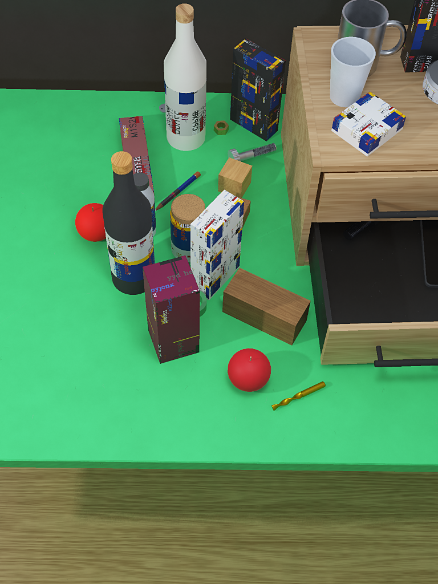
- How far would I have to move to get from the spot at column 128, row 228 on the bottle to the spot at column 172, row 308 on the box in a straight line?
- 0.5 feet
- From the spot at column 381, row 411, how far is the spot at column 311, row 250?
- 1 foot
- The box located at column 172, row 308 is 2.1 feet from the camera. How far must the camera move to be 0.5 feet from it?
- 1.6 feet
